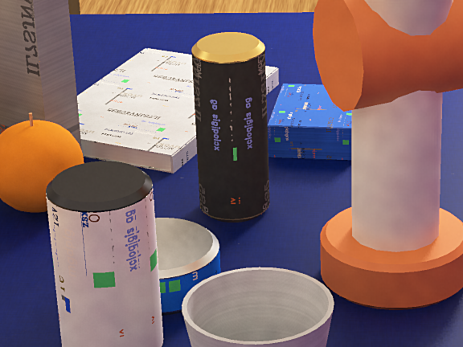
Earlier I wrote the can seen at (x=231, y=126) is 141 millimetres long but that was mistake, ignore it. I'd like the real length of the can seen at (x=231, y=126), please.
140 millimetres

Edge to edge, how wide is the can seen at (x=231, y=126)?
52 millimetres

